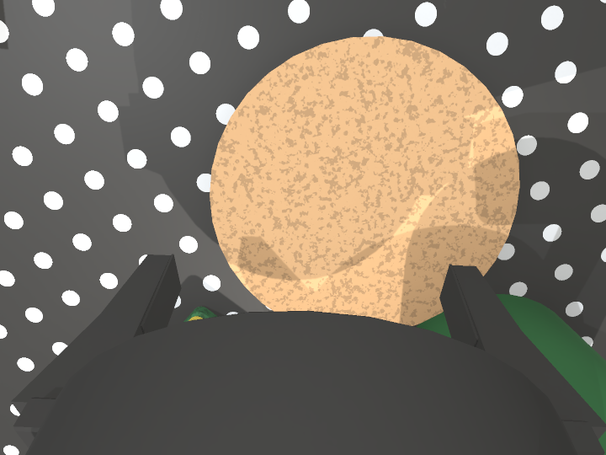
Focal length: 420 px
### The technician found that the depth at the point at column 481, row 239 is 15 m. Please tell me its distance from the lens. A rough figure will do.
15 m can't be right. It looks like about 15 cm.

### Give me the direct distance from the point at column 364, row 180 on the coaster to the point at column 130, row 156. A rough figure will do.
It comes to 8 cm.

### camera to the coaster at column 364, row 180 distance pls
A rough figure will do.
It's roughly 14 cm from the lens.

